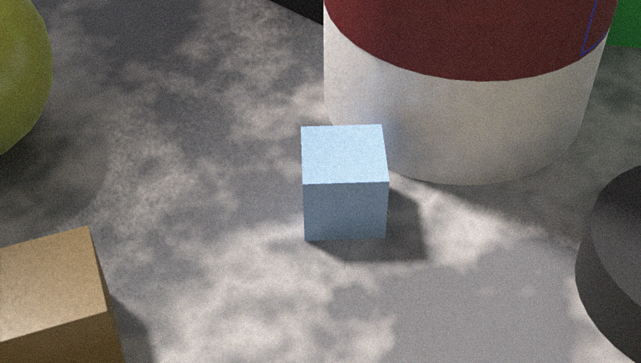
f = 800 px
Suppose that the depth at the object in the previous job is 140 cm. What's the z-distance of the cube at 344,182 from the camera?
Approx. 21.3 cm.

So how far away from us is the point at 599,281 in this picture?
Approx. 20.1 cm.

